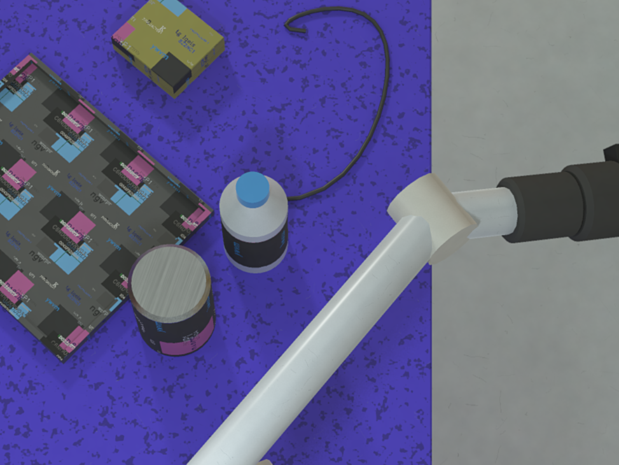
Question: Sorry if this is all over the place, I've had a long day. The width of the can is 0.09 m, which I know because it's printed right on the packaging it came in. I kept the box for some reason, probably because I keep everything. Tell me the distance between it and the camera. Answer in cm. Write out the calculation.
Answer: Physical span ≈ 9.0 cm (your figure)
Opposite edges: (133, 311), (211, 289)
Span in pixels = sqrt((211 - 133)^2 + (311 - 289)^2) = 81 px
Focal length ≈ 1580 px
Depth = focal length * physical span / span in pixels = 1580 * 9.0 / 81 = 175.6 cm
